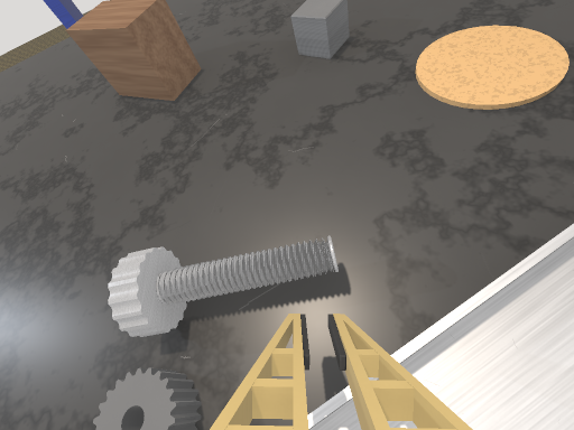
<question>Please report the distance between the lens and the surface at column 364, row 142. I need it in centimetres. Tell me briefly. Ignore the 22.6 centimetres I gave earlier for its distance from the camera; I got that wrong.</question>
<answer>Estimated at 21.6 centimetres.</answer>
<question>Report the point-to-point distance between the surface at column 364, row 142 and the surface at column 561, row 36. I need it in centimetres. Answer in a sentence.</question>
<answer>They're about 17.8 centimetres apart.</answer>
